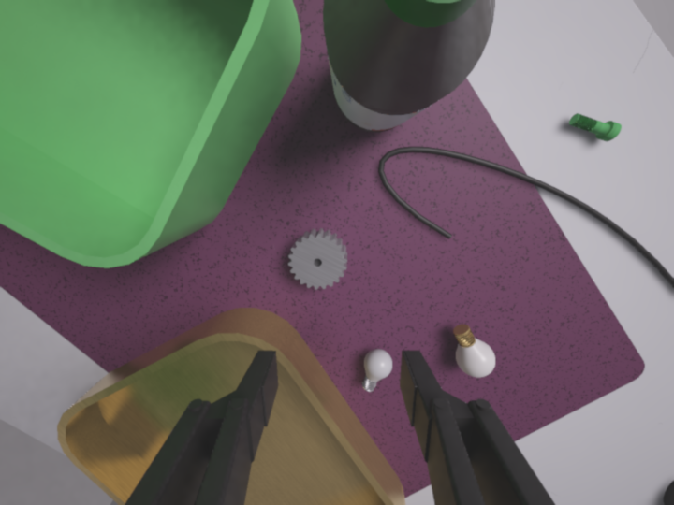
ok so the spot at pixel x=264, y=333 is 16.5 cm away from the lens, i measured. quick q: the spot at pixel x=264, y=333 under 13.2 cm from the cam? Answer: no
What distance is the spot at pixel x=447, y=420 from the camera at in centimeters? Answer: 7
